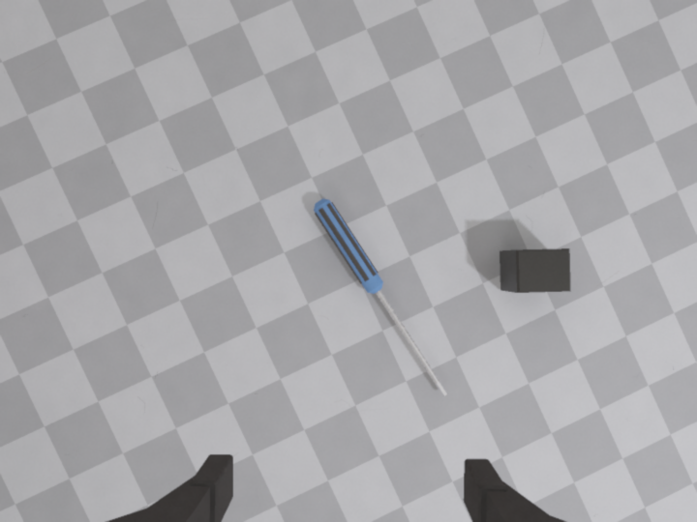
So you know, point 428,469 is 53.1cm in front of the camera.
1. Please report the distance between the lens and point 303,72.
Approximately 52.5cm.
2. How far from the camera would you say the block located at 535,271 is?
Approximately 48.9cm.
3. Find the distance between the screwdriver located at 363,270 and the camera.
Approximately 51.1cm.
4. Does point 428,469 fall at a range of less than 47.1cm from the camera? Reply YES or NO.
NO.
